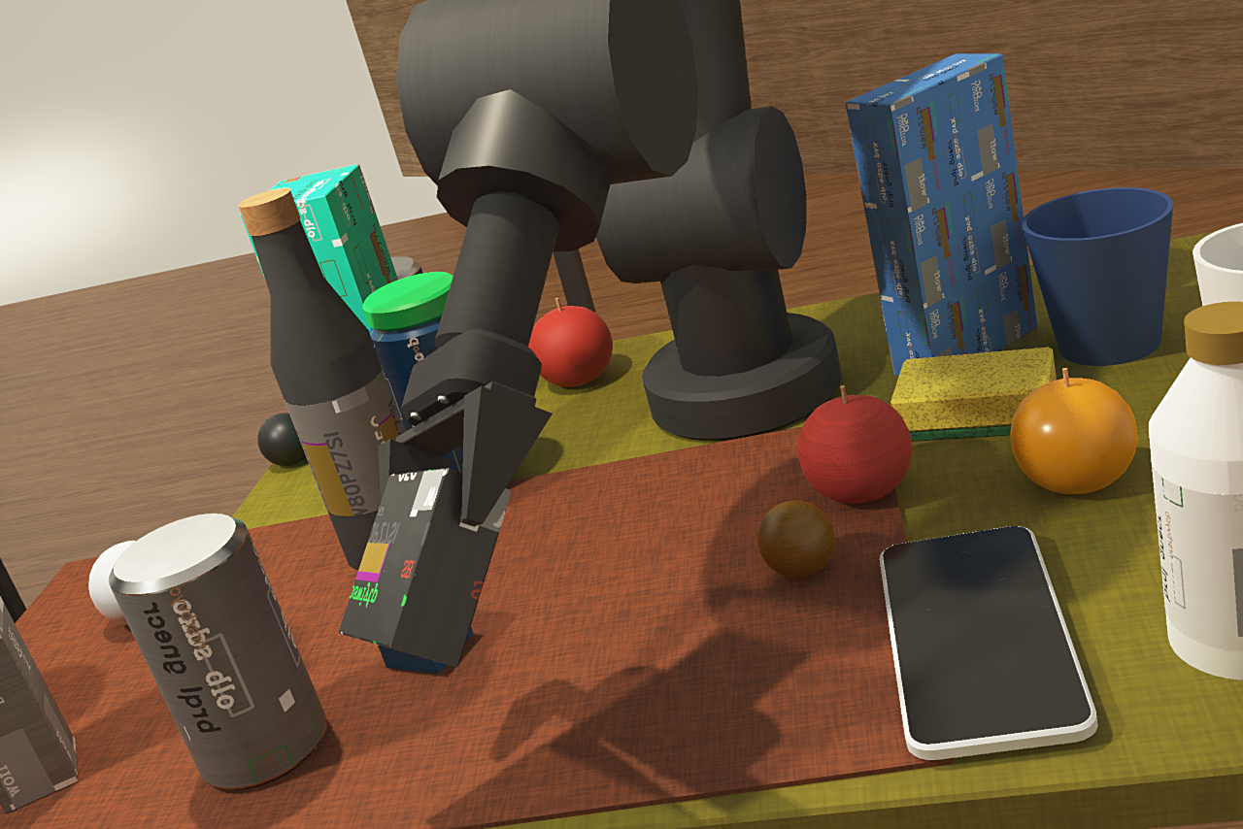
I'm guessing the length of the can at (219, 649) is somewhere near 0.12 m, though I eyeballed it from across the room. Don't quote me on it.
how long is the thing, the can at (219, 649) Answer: Around 0.133 m
